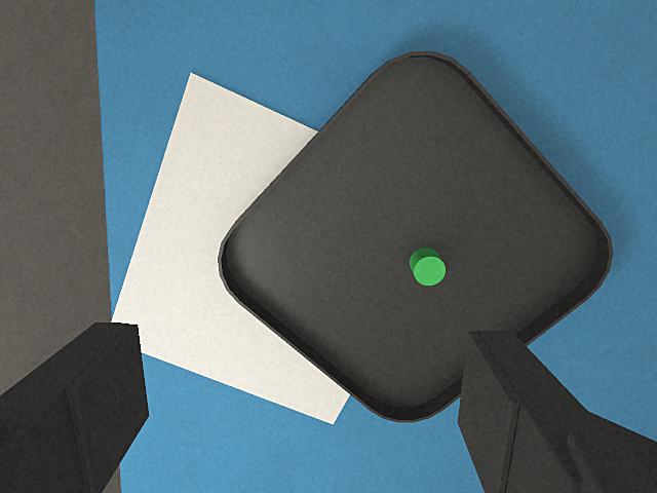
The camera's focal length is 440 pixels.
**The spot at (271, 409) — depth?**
The spot at (271, 409) has a depth from the camera of 436 mm.

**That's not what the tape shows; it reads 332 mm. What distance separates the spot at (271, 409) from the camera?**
Measured from the camera, the spot at (271, 409) is 332 mm away.

